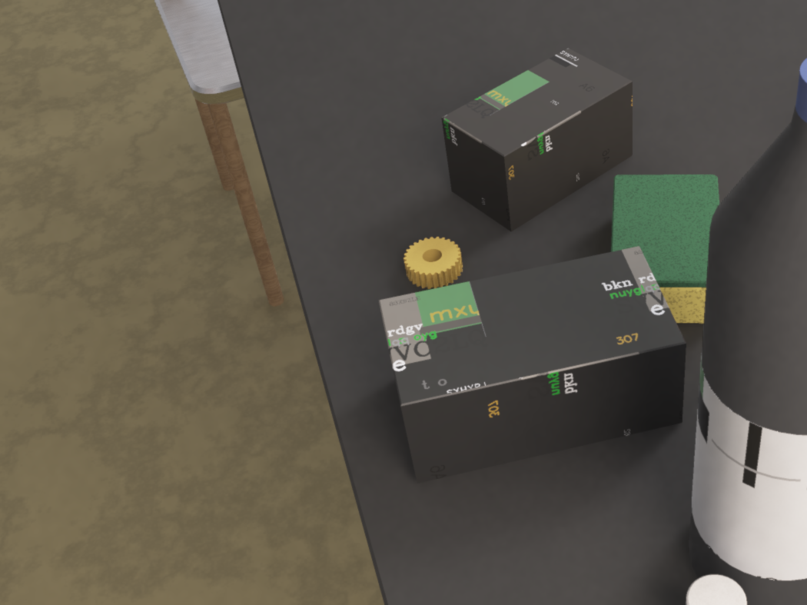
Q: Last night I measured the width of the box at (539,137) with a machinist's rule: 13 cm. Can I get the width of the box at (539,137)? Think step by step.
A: True size ≈ 13.0 cm (as stated)
Answer: 13.0 cm
